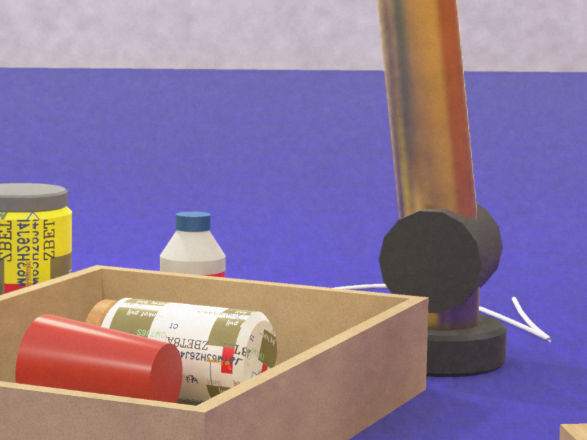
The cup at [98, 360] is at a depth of 51.9 in.
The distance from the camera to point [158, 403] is 44.3 in.
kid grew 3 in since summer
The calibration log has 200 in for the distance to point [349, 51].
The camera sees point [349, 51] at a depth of 200 in.
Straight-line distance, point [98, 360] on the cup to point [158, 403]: 8.2 in.
